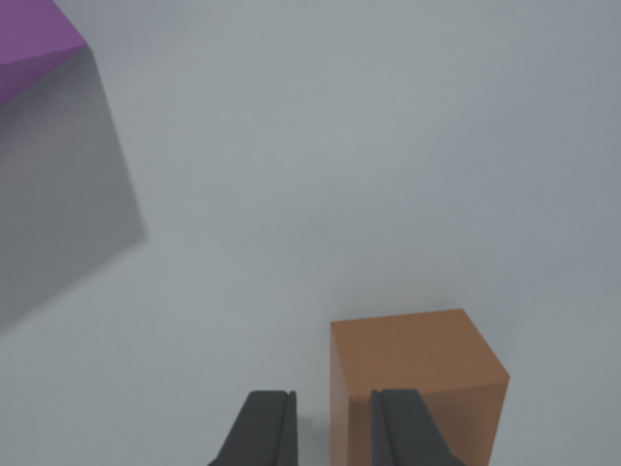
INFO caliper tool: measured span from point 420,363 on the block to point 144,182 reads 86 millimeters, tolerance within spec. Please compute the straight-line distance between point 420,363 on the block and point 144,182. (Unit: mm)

86 millimeters

